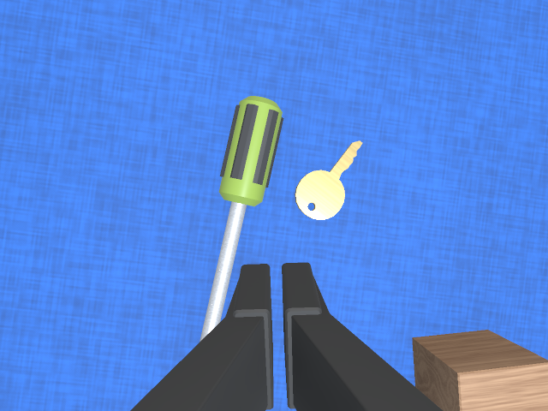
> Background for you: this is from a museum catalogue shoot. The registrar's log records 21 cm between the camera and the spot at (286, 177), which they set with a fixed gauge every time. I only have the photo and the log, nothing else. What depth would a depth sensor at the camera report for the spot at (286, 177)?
21 cm.
